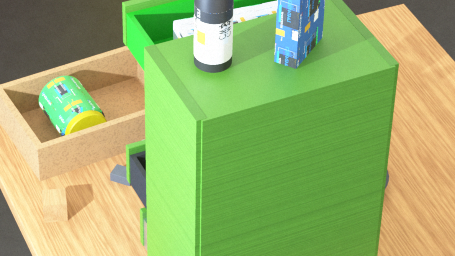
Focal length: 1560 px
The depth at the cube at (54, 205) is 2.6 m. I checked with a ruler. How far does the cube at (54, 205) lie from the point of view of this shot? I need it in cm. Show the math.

Depth = 260.0 cm (from the question)
There's nothing to calculate: the depth is 260.0 cm.
